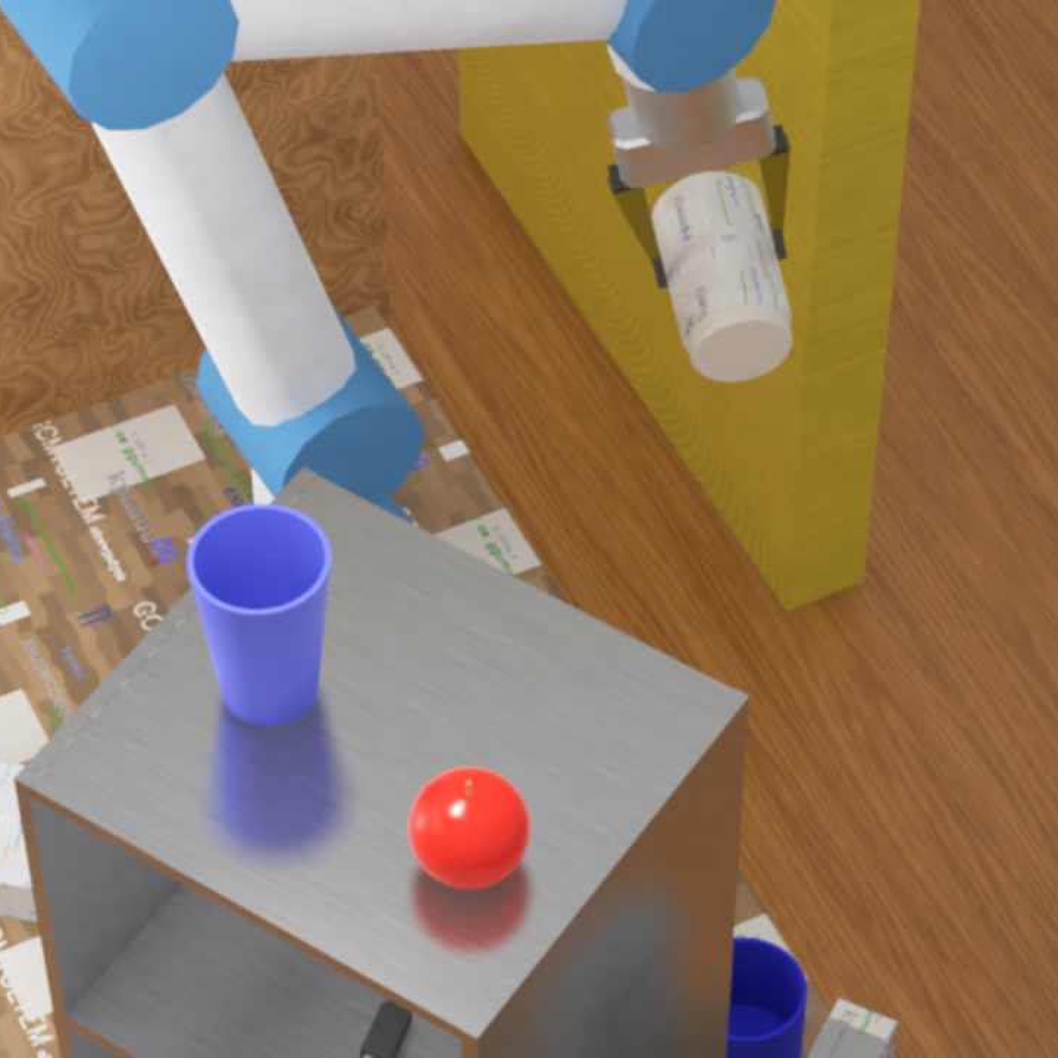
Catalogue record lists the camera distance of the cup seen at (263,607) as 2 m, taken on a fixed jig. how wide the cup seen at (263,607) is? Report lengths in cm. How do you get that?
Distance from the camera ≈ 200.0 cm (from the question)
Edge pixels: (204, 630), (326, 597)
Span in pixels = √((326 - 204)² + (630 - 597)²) = 126 px
Focal length ≈ 4020 px
True span = distance from the camera · span in pixels / focal length = 200.0 · 126 / 4020 = 6.3 cm
